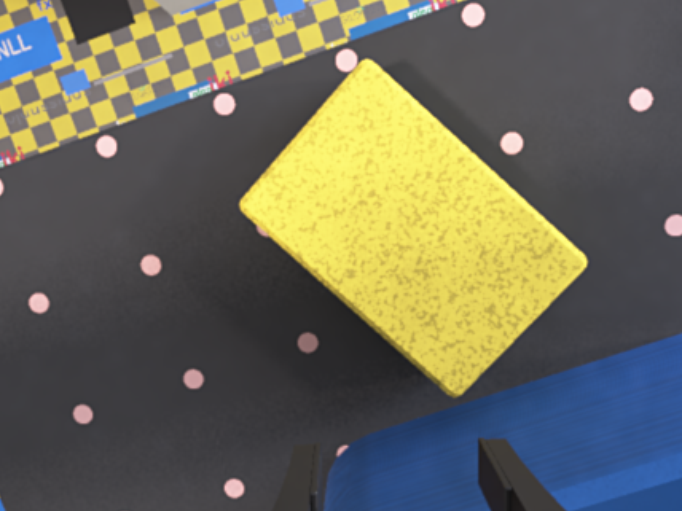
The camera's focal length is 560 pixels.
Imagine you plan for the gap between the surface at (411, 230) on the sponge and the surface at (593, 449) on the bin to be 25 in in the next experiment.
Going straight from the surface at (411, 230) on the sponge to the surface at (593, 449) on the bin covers 3 in.
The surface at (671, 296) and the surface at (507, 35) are 5 in apart.
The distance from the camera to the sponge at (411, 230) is 7 in.
